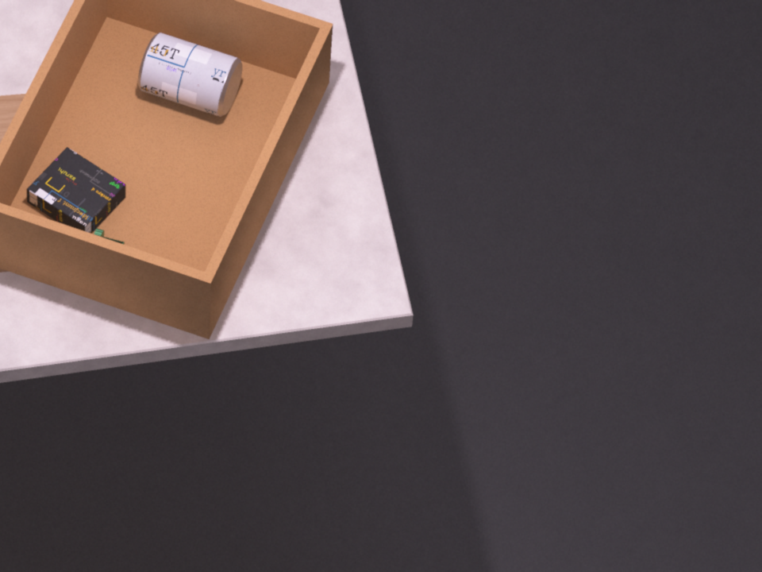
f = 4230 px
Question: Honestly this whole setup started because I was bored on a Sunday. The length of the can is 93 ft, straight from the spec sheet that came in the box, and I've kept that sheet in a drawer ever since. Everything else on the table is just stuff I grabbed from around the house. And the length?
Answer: It looks closer to 0.4 ft, so I'd double-check that 93 ft.

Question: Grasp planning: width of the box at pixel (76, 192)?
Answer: ~0.3 ft

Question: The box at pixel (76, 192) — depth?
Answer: ~16.5 ft

